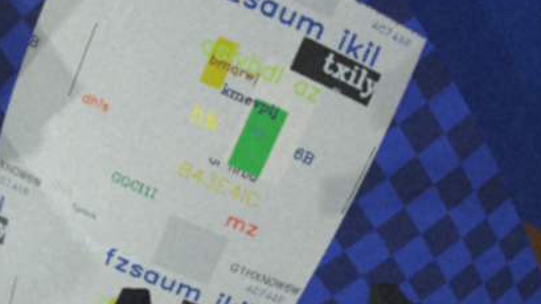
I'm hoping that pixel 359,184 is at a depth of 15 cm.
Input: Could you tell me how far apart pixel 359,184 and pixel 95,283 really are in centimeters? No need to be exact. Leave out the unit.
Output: 17
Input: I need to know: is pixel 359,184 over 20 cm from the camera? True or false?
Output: true
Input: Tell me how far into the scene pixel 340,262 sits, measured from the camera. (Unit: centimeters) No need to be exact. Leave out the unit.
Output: 25
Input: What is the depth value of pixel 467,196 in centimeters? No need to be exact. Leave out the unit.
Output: 25
